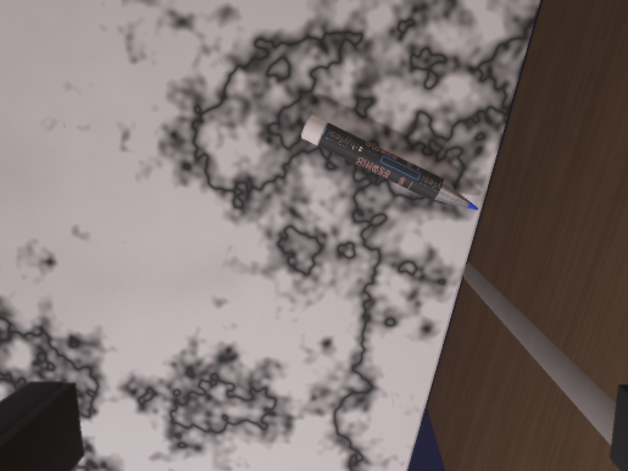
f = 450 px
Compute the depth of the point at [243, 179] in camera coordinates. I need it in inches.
about 11 inches
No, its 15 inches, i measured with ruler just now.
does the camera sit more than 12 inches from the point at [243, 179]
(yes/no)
yes
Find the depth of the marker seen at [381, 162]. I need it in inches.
about 14 inches
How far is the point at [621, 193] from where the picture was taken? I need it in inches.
about 29 inches
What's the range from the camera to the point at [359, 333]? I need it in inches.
about 16 inches
